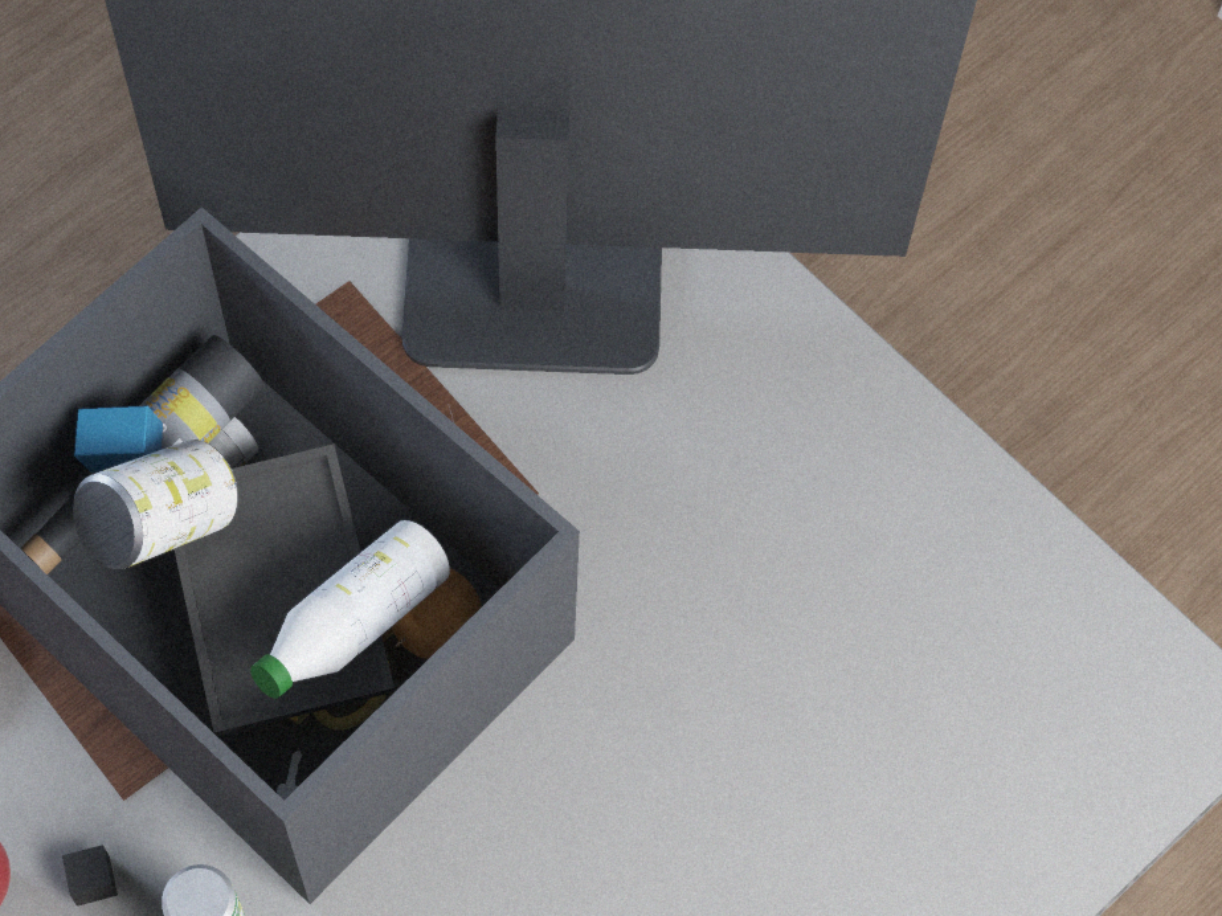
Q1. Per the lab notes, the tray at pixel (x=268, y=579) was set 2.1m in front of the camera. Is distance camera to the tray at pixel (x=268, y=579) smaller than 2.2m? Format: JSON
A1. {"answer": true}

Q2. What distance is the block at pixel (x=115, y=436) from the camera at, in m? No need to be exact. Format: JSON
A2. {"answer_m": 2.1}

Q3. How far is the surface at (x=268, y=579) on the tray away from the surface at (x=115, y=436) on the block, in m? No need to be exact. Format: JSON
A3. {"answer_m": 0.2}

